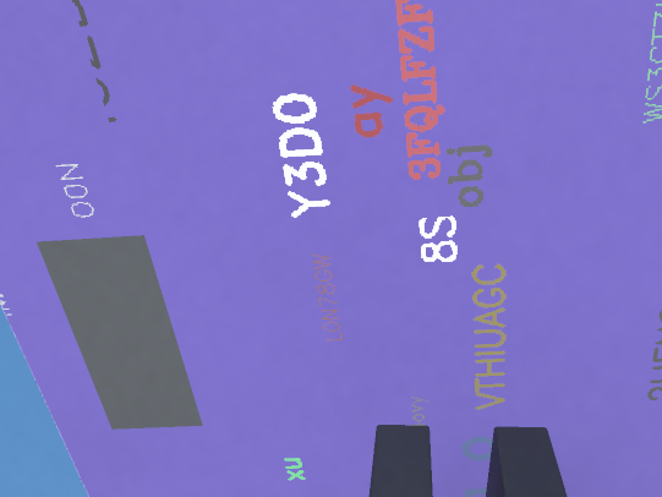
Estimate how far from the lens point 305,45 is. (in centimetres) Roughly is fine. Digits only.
10
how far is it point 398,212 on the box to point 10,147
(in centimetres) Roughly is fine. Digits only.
6
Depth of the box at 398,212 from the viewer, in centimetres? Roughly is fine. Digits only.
11
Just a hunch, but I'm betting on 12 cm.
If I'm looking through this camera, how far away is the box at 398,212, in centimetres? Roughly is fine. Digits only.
11
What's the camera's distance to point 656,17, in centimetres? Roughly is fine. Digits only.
9
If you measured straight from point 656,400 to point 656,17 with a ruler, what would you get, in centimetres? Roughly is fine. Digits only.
7
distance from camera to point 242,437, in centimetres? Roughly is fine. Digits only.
14
